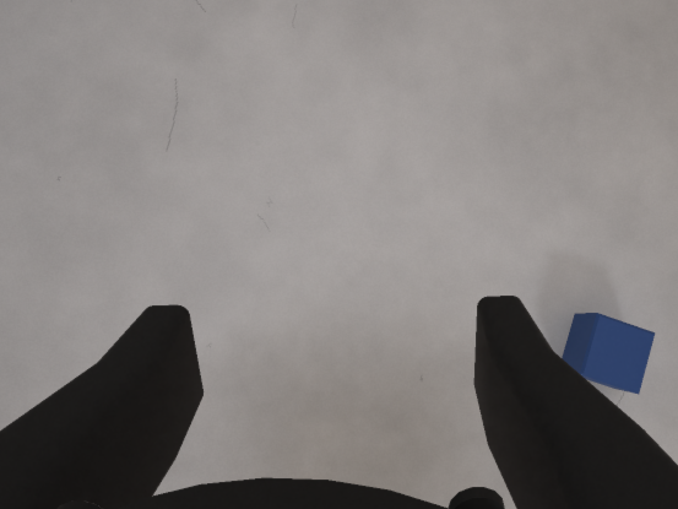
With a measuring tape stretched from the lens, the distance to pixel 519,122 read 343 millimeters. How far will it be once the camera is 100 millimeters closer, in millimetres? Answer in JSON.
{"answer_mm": 243}
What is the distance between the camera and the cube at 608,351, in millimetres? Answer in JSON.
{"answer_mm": 297}
